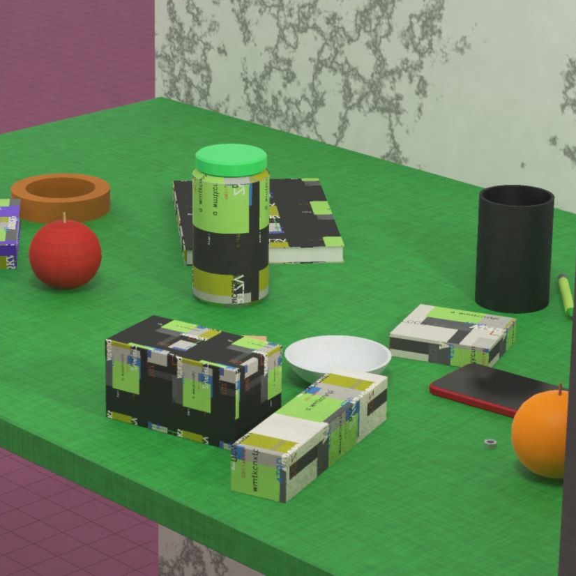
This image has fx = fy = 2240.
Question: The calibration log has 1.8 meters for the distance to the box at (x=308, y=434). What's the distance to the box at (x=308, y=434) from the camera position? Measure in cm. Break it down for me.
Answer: Distance from the camera ≈ 180.0 cm (your figure)
There's nothing to calculate: the depth is 180.0 cm.
